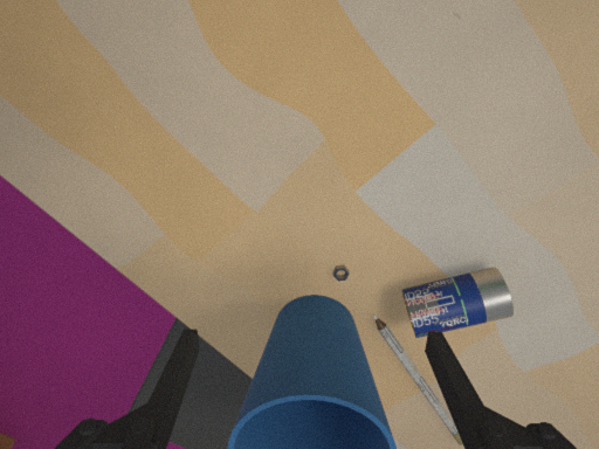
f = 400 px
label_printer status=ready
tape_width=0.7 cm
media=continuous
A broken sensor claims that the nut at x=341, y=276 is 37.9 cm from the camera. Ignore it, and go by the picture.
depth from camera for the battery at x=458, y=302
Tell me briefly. Depth: 24.6 cm.
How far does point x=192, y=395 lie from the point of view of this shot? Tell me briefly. Point x=192, y=395 sits about 32.9 cm away.
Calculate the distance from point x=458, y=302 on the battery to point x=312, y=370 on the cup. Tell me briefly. I get 10.5 cm.
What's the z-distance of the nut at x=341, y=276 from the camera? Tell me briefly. Its depth is about 27.5 cm.
